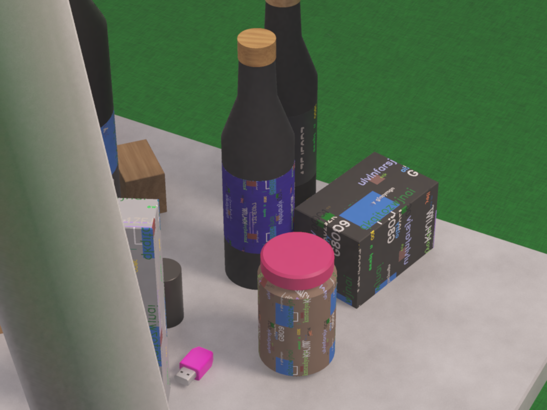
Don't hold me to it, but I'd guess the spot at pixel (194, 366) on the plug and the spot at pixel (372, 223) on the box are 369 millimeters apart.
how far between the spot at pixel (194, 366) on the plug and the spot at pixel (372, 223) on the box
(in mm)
188
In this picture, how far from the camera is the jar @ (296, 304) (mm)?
1173
